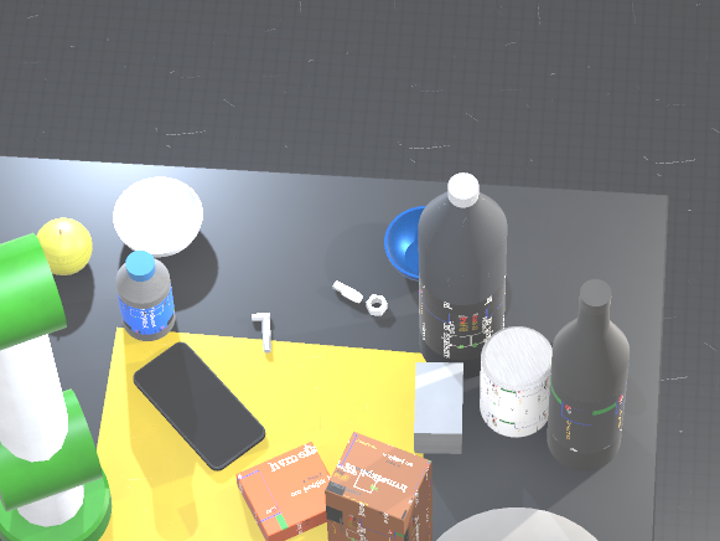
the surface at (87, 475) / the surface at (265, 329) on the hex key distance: 0.31 m.
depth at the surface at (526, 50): 4.36 m.
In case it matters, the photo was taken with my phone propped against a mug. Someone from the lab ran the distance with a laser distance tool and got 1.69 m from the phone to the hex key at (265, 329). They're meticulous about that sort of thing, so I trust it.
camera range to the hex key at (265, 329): 1.69 m.
